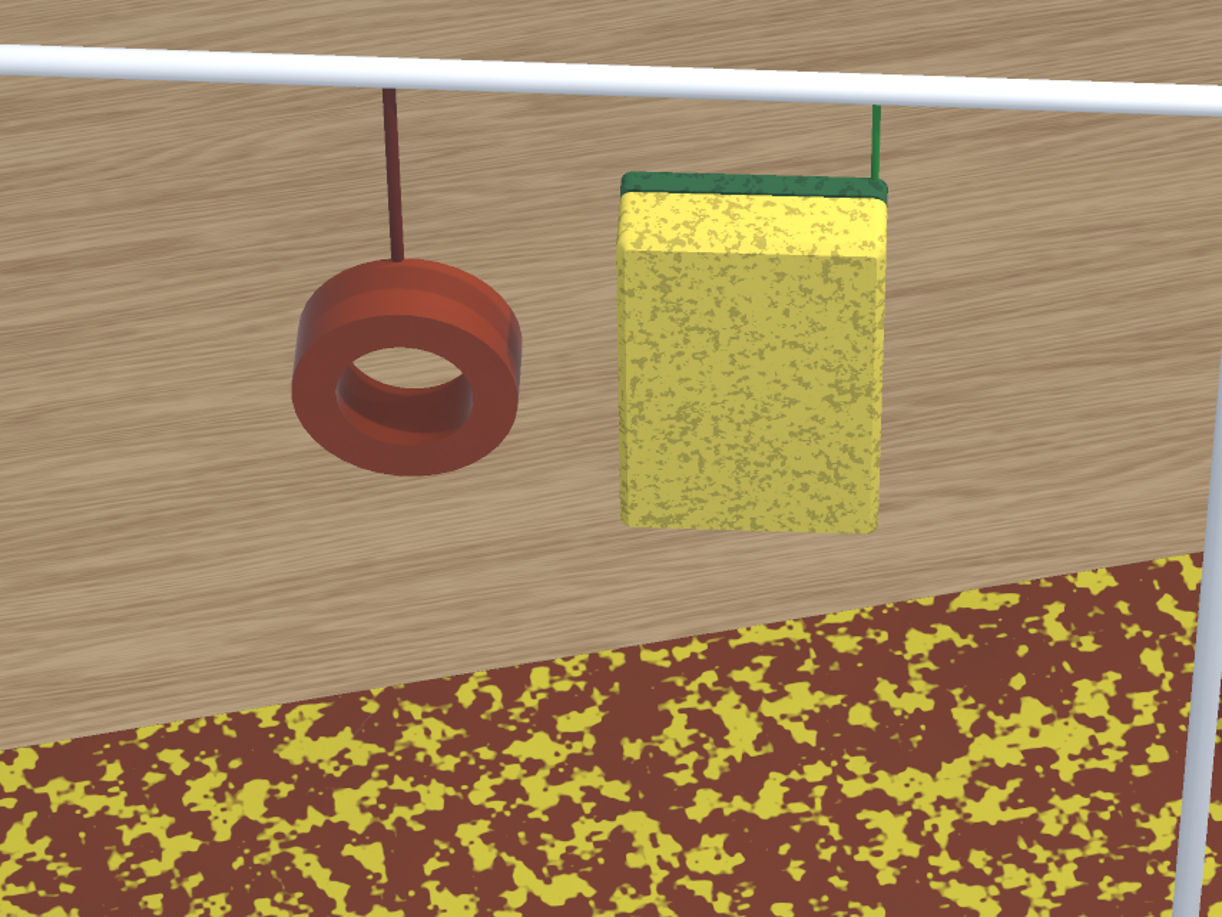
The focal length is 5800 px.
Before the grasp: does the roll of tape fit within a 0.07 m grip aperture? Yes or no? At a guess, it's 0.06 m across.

Yes.

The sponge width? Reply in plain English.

The true width of the sponge is 0.06 m.

